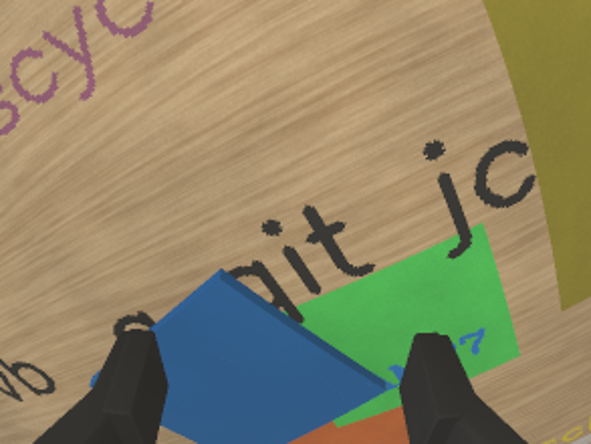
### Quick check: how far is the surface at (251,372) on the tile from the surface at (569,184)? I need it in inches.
As the crow flies, the surface at (251,372) on the tile to the surface at (569,184) is 4.3 in.

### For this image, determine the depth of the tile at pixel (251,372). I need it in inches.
In camera coordinates, the tile at pixel (251,372) has a depth of 5.4 in.

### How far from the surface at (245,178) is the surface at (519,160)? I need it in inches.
The Euclidean distance from the surface at (519,160) to the surface at (245,178) measures 2.7 in.

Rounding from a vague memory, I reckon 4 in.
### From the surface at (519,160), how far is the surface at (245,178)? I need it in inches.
Going straight from the surface at (519,160) to the surface at (245,178) covers 2.7 in.

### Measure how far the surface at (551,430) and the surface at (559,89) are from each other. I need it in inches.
Measured point to point, the surface at (551,430) and the surface at (559,89) are 6.8 in apart.

